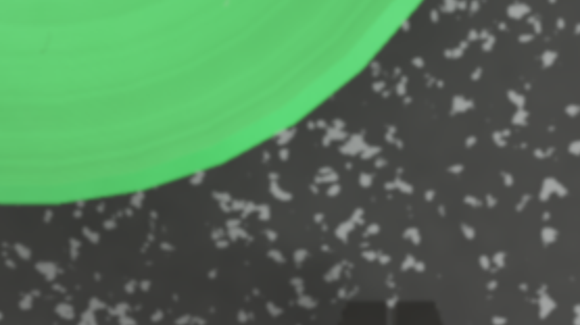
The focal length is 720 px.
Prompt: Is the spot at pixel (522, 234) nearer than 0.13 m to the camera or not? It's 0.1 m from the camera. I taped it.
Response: Yep.

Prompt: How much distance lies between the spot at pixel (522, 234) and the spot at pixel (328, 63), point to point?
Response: 0.04 m.

